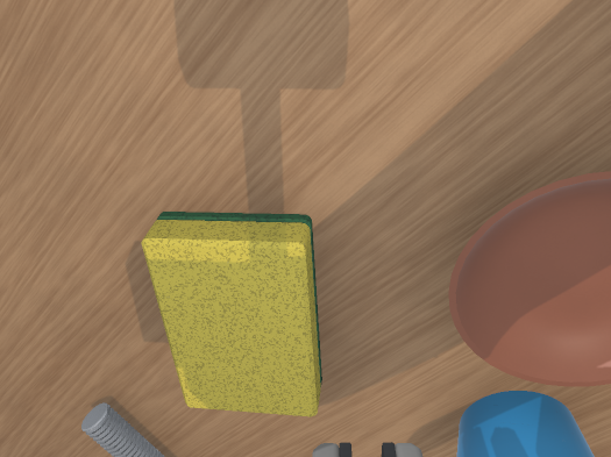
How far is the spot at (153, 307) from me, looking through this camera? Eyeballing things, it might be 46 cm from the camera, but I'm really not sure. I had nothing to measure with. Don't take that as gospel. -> 29 cm
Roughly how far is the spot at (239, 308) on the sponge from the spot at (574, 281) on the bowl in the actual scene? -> 14.8 cm
